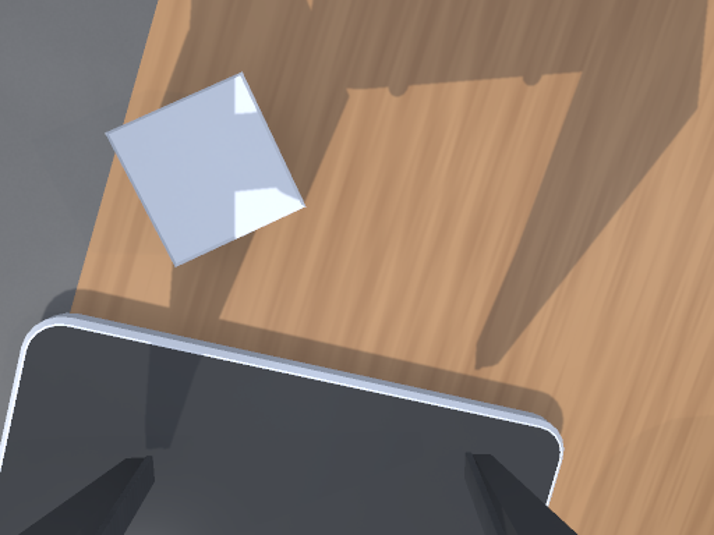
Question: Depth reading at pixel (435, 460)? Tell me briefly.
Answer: I'd say 153mm.

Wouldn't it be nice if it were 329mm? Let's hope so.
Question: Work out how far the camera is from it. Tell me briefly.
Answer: I'd say 153mm.

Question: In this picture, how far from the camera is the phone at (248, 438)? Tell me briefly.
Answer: About 146mm.

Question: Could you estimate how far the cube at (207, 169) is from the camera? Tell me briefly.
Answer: Its depth is about 115mm.

